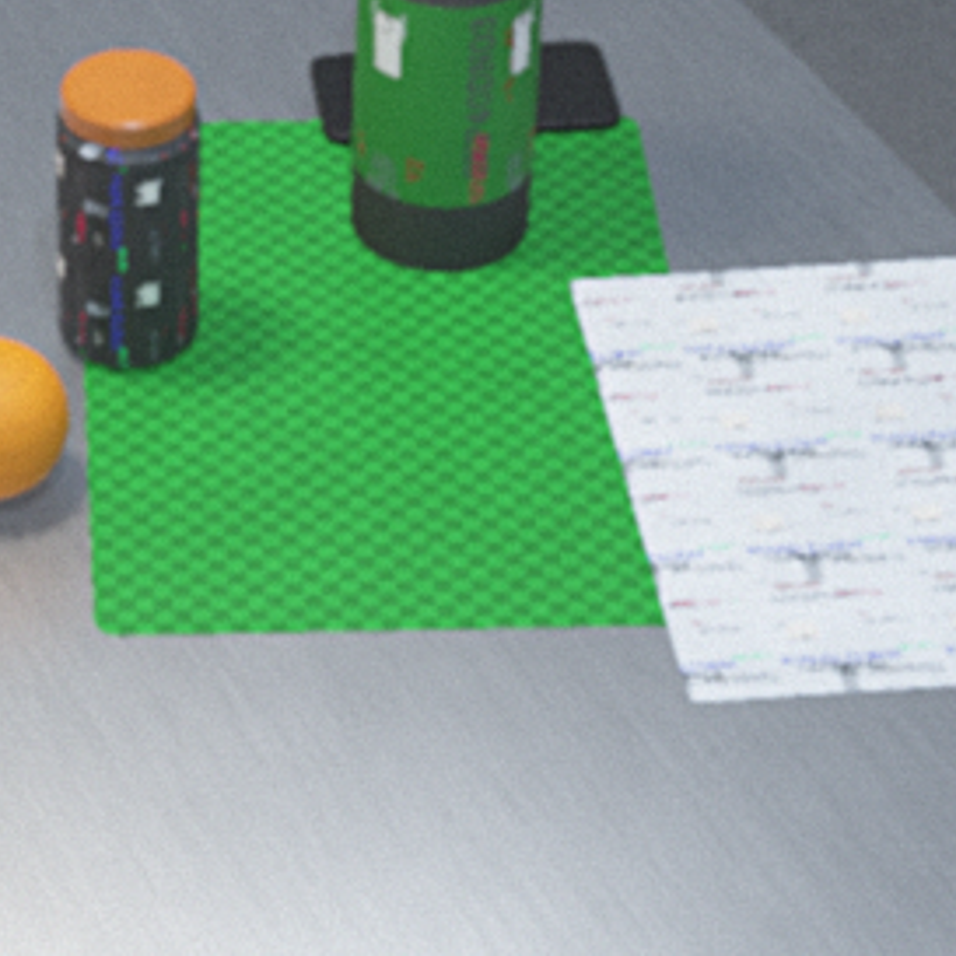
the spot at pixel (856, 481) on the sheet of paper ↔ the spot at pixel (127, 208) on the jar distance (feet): 1.2
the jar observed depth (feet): 6.8
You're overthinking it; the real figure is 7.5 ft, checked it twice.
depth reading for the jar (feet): 7.5
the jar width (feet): 0.2
